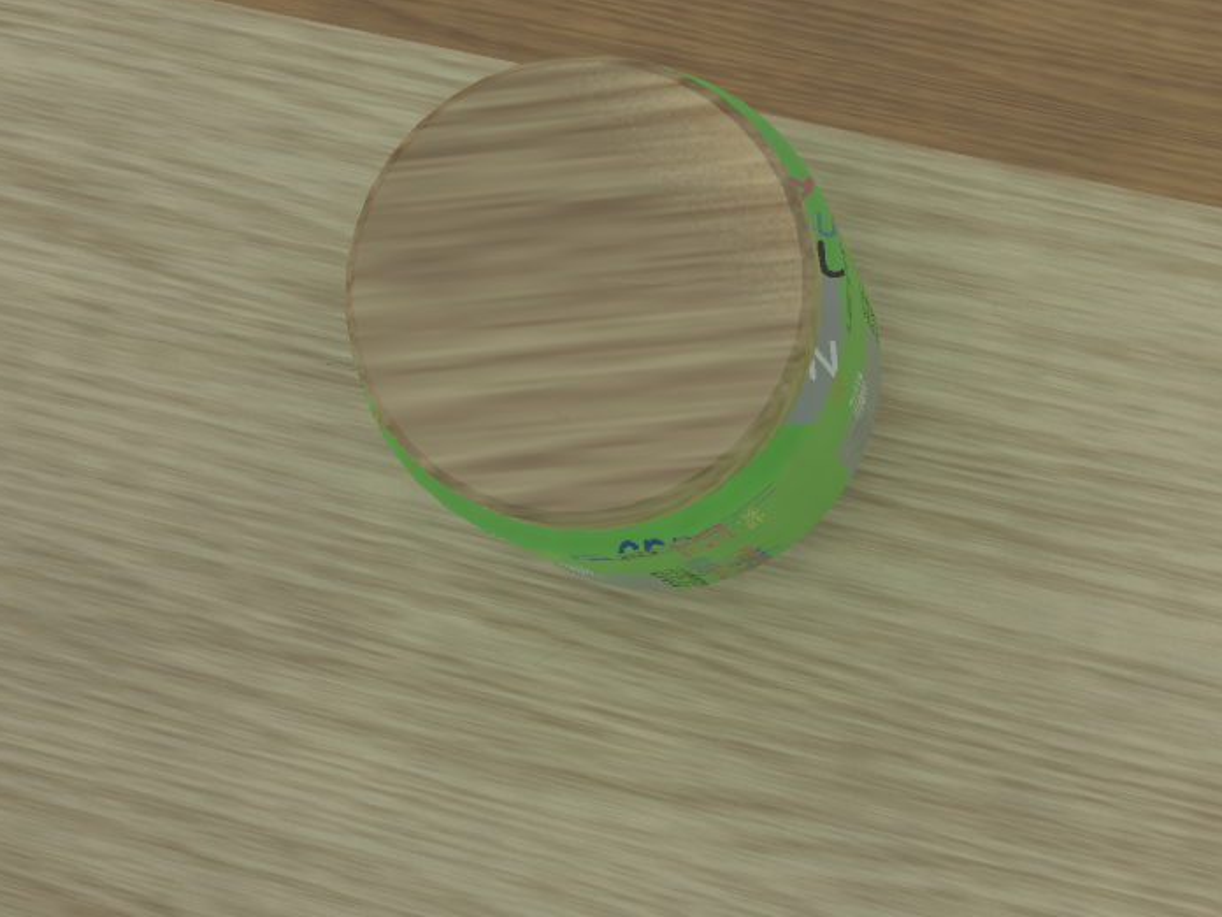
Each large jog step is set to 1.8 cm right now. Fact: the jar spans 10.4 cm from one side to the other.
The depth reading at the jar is 62.3 cm.
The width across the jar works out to 10.4 cm.
